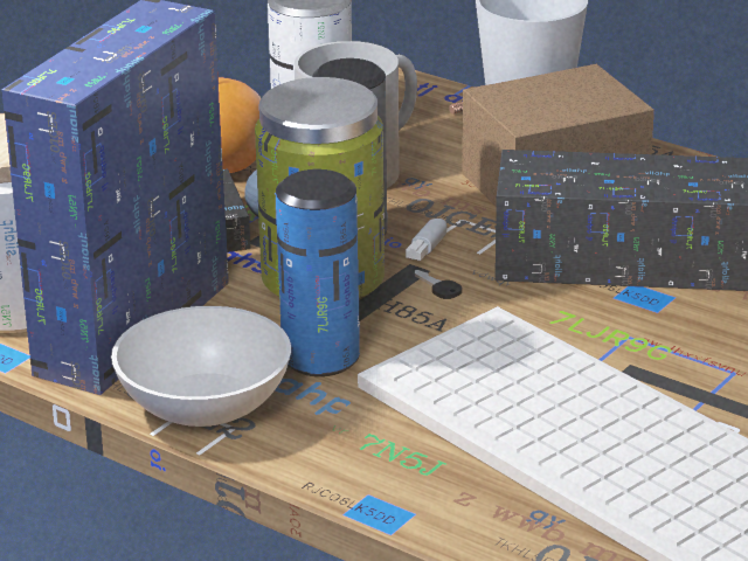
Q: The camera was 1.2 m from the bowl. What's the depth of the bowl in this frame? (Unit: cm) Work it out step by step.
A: Depth = 120.0 cm (your figure)
Answer: 120.0 cm
